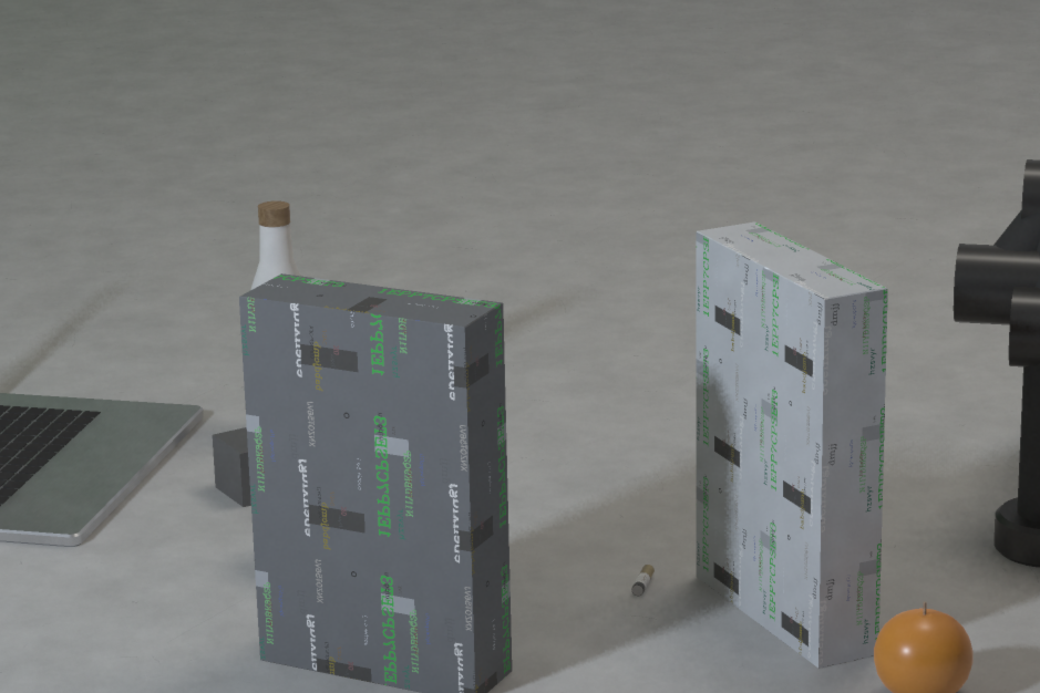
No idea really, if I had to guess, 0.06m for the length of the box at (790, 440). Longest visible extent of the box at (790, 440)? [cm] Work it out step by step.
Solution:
Depth ≈ 226.5 cm
Edge pixels: (787, 643), (792, 240)
Apparent span = √((792 - 787)² + (643 - 240)²) = 403 px
Focal length ≈ 2860 px
Actual span = depth · apparent span / focal length = 226.5 · 403 / 2860 = 31.9 cm
